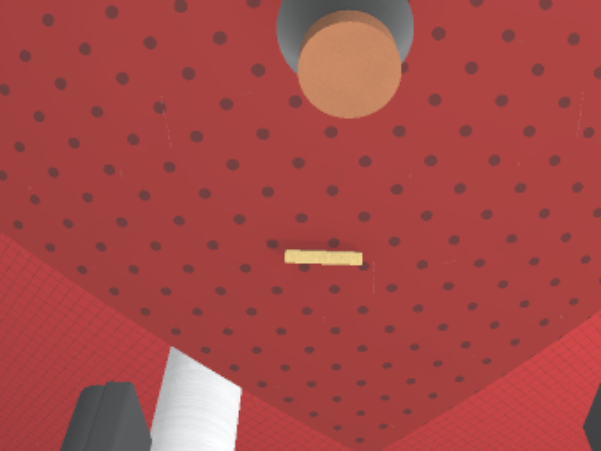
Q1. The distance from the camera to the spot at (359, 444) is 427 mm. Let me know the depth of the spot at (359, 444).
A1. 427 mm.

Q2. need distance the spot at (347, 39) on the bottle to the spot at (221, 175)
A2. Approximately 171 mm.

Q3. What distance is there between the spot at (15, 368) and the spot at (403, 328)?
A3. Approximately 1423 mm.

